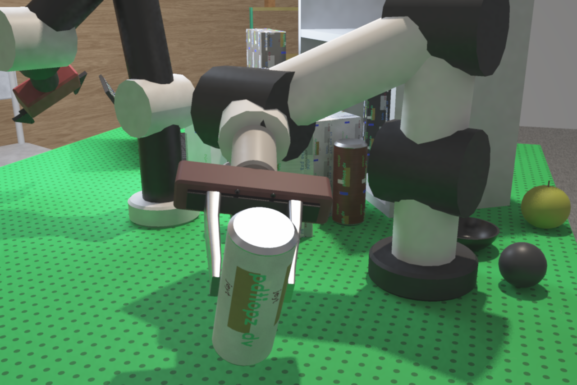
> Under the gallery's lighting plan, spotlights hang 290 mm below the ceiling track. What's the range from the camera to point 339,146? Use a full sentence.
The distance from the camera to point 339,146 is 895 mm.
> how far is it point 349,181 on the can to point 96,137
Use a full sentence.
Measured point to point, point 349,181 on the can and point 96,137 are 914 mm apart.
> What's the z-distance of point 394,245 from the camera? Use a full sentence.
Relative to the camera, point 394,245 sits at a depth of 733 mm.
